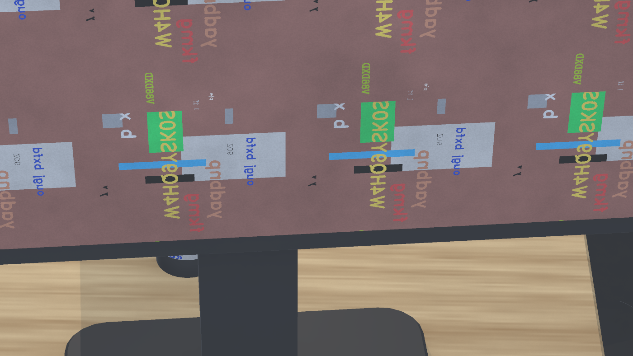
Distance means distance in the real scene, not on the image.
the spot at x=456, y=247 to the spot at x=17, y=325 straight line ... 28.9 cm
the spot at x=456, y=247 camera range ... 124.7 cm
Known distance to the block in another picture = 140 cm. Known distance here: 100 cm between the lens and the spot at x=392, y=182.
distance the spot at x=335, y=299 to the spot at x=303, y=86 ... 26.5 cm
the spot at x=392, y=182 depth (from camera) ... 100 cm
